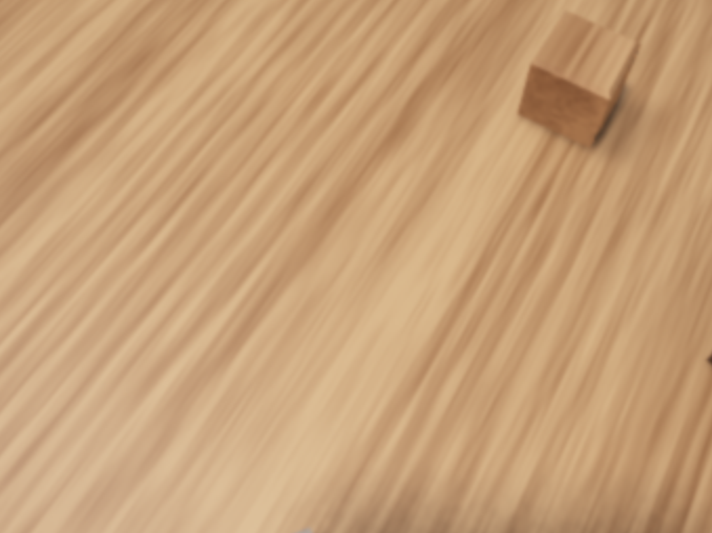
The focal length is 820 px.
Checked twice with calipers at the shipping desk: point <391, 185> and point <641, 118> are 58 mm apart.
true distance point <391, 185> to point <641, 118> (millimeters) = 58
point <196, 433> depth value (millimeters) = 140
